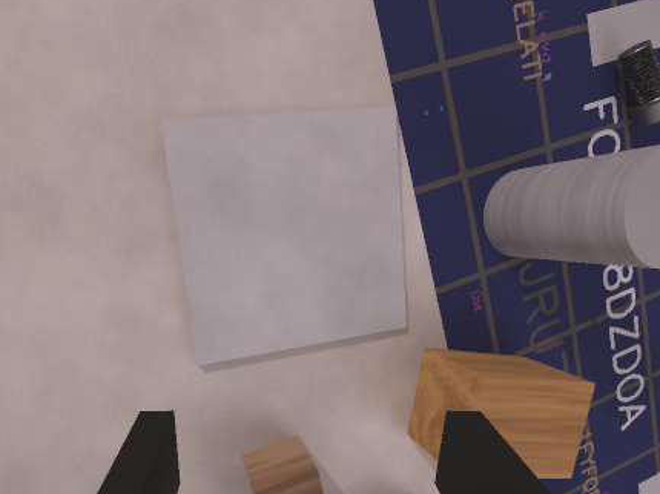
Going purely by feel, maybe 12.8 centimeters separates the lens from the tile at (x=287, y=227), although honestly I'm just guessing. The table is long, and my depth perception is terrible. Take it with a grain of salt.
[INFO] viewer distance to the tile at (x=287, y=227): 16 centimeters
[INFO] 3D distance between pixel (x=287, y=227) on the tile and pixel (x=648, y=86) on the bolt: 18.3 centimeters
